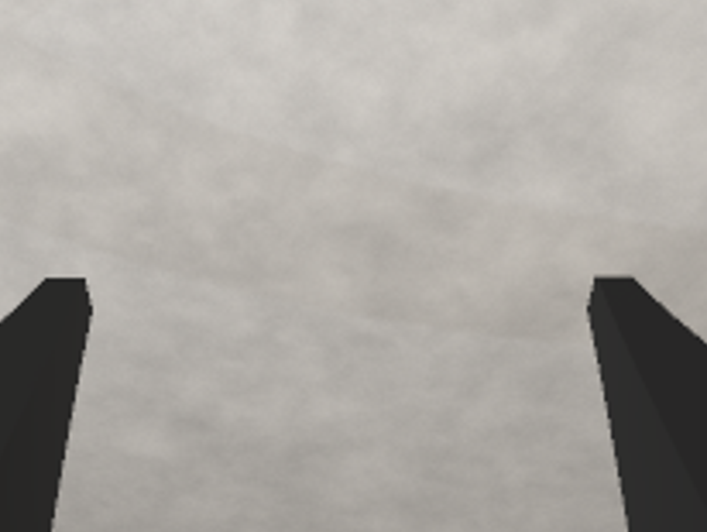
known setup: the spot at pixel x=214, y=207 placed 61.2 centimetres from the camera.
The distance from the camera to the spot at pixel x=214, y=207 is 61.2 centimetres.
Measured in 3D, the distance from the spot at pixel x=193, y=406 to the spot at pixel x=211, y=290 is 14.1 centimetres.
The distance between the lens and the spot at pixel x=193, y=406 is 77.1 centimetres.
